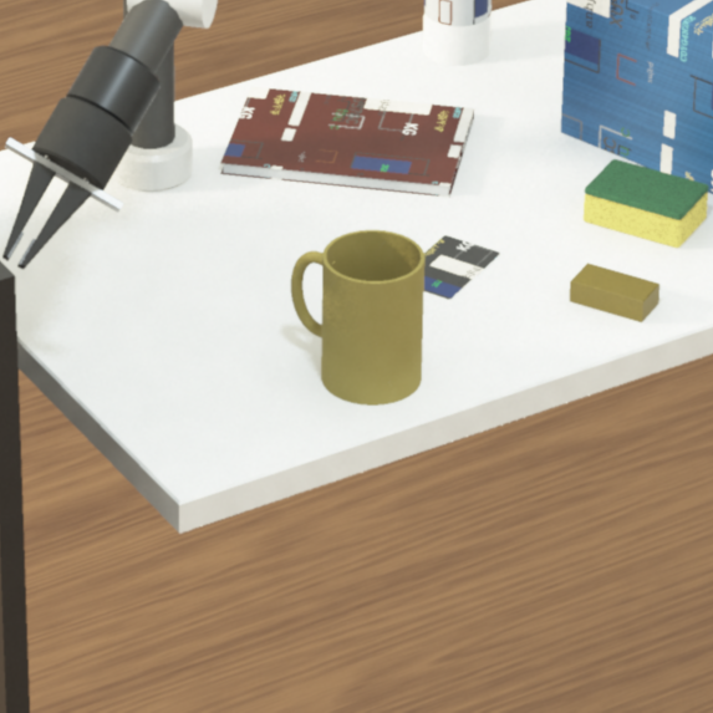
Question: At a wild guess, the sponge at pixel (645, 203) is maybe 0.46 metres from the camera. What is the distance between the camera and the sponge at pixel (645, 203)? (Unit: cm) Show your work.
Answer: Real size ≈ 10.1 cm
Edge pixels: (586, 186), (704, 219)
Size in the image = √((704 - 586)² + (219 - 186)²) = 123 px
Focal length ≈ 4170 px
Depth = focal length · real size / size in the image = 4170 · 10.1 / 123 = 342.4 cm
